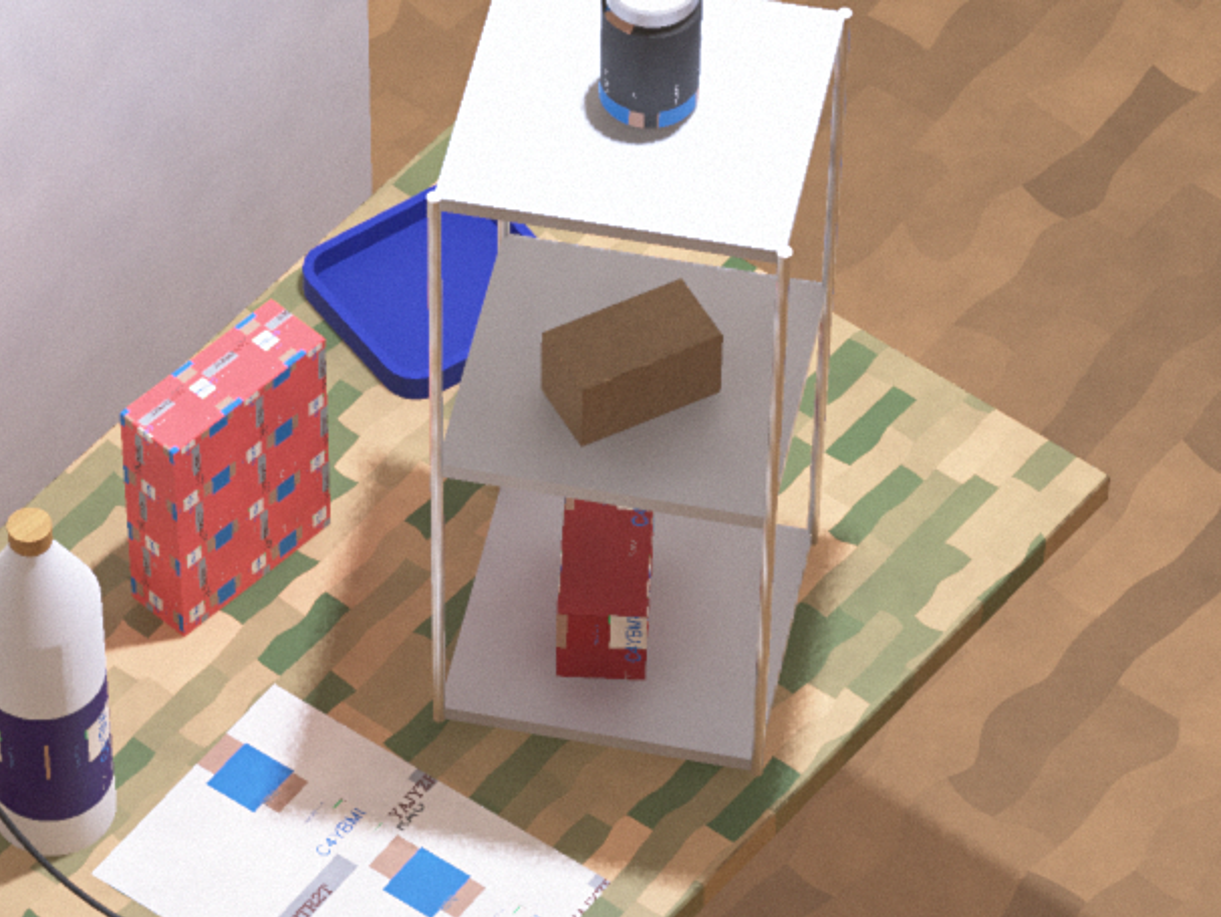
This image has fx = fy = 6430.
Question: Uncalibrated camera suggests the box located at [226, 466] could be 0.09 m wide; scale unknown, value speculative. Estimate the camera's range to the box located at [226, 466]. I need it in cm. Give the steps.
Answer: True size ≈ 17.7 cm
Edge pixels: (129, 542), (325, 390)
Size in pixels = √((325 − 129)² + (542 − 390)²) = 248 px
Distance from the camera = focal length × true size ÷ size in pixels = 6430 × 17.7 ÷ 248 = 458.9 cm
